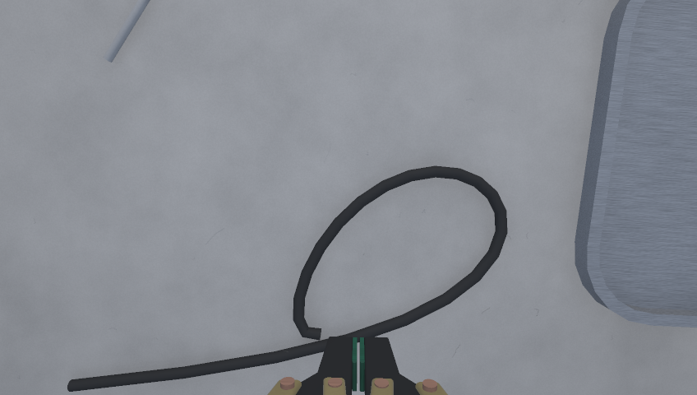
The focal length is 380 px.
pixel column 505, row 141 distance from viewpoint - 220 mm
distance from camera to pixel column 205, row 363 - 231 mm
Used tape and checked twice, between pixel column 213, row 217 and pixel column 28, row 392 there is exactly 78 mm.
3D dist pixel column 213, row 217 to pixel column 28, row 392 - 78 mm
